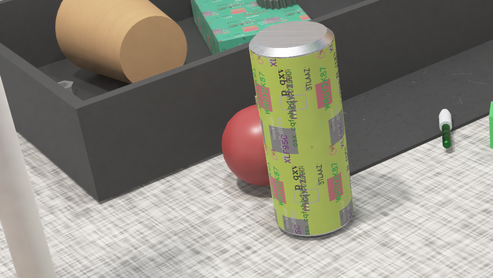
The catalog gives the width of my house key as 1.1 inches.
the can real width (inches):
2
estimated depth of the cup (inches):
32.4
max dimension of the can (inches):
5.5
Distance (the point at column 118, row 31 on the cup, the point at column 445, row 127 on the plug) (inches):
11.4
